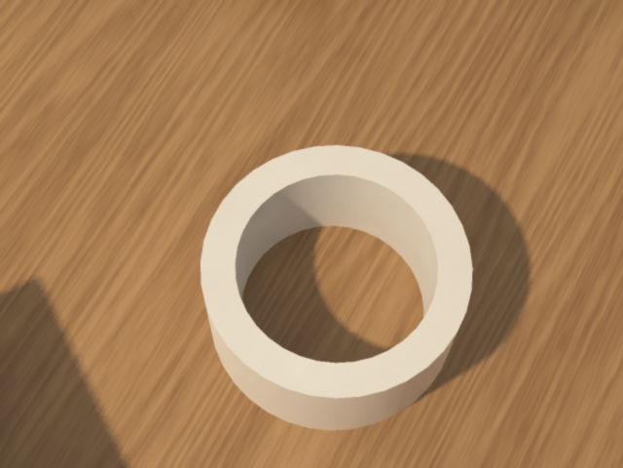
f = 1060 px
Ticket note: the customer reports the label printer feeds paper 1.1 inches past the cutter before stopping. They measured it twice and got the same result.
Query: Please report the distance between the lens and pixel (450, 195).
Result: Approximately 18.3 inches.
